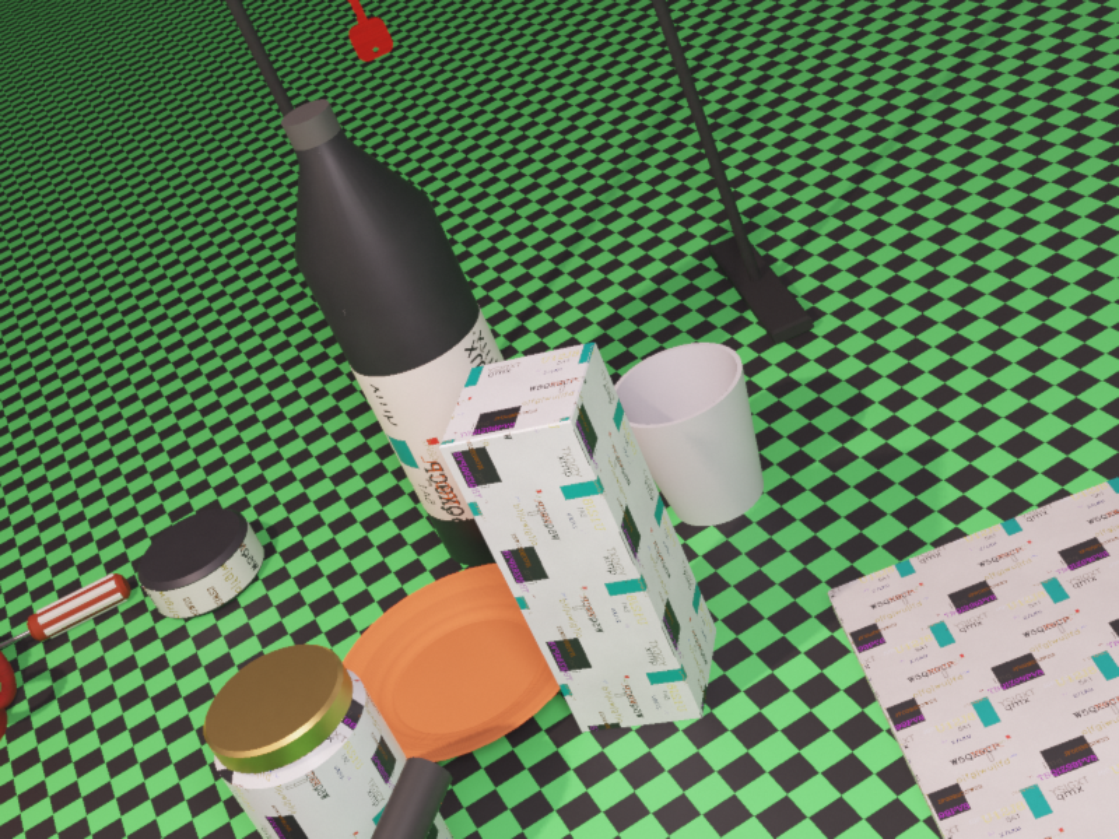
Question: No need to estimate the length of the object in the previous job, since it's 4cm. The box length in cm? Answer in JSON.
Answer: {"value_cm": 21.3}

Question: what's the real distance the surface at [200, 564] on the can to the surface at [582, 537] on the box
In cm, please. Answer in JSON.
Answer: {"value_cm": 40.4}

